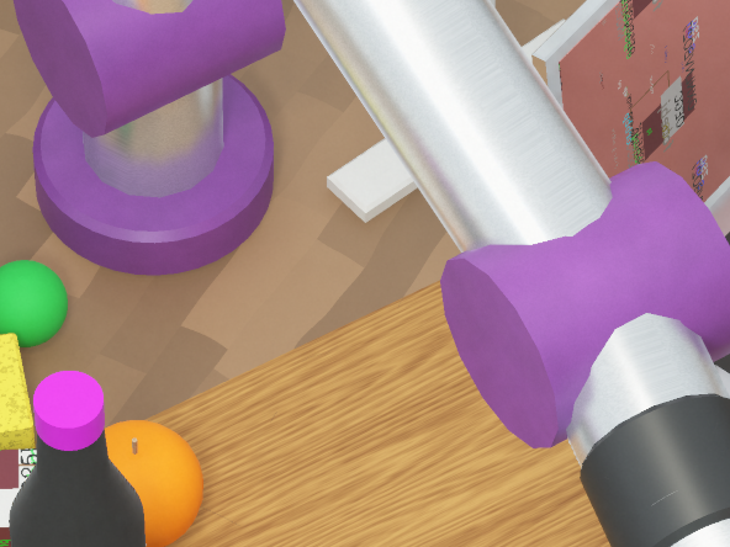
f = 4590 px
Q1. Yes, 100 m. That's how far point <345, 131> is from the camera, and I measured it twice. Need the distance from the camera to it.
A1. I think there's been a mix-up: it looks like 2.3 m, not 100 m.

